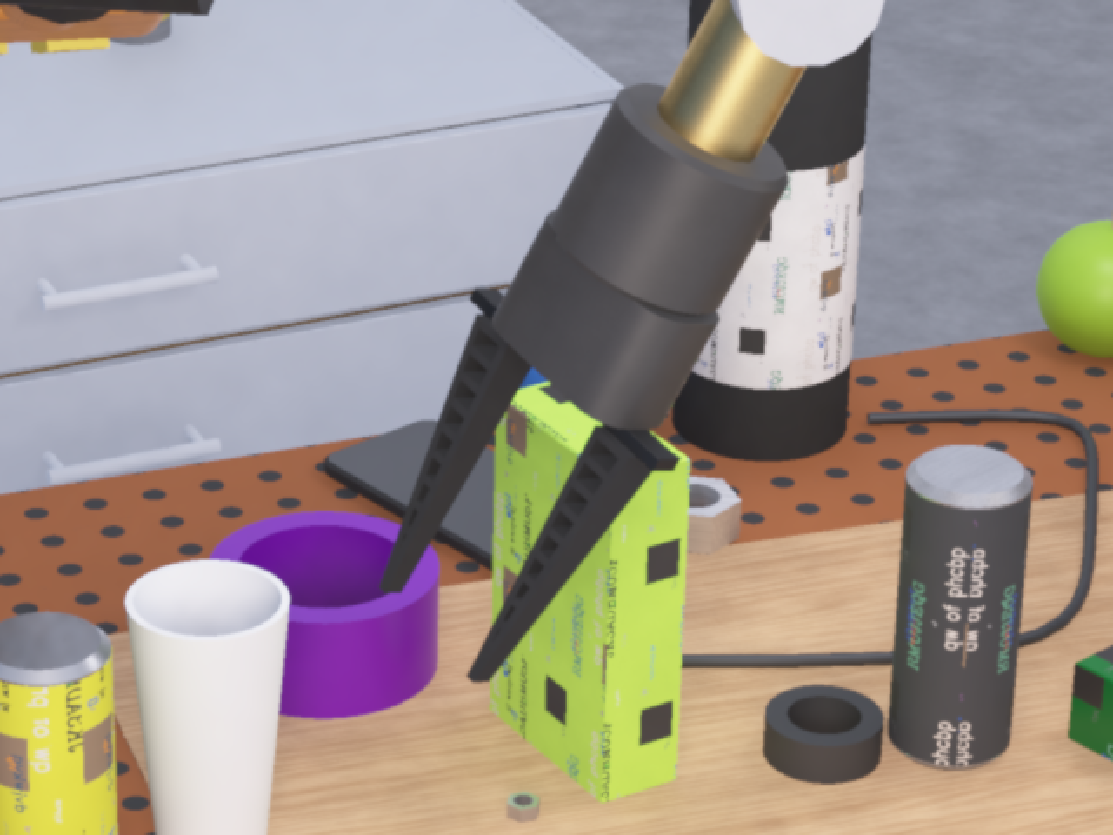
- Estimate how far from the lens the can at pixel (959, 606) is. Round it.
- 6 feet
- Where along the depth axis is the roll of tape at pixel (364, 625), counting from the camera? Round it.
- 6 feet
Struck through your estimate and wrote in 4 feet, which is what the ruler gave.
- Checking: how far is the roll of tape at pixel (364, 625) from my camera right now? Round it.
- 4 feet
